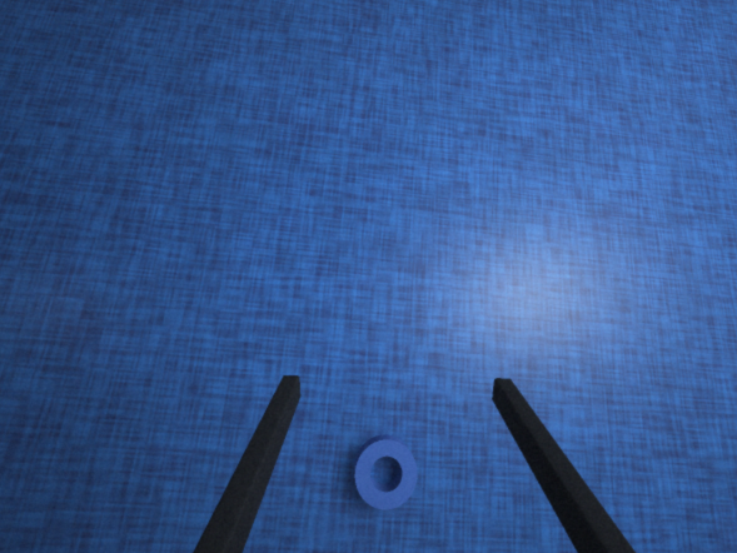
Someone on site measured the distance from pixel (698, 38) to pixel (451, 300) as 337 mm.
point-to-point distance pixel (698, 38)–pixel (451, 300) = 337 mm
